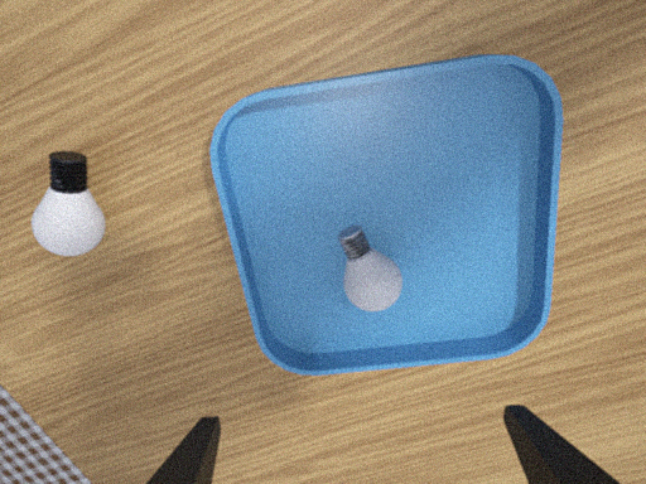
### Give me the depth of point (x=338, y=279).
The range from the camera to point (x=338, y=279) is 10 inches.

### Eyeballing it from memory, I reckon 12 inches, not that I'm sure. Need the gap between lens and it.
The distance from the camera to point (x=338, y=279) is 10 inches.

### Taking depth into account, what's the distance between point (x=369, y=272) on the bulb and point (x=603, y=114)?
In the real scene, point (x=369, y=272) on the bulb and point (x=603, y=114) are separated by 5.5 inches, point to point.

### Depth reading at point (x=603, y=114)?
The camera is separated from point (x=603, y=114) by 8.5 inches.

